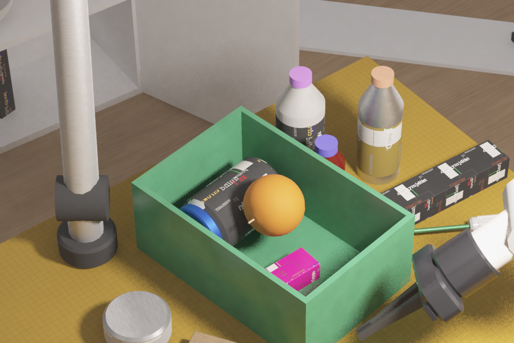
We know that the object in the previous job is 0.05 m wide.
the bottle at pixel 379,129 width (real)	0.06 m
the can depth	2.09 m
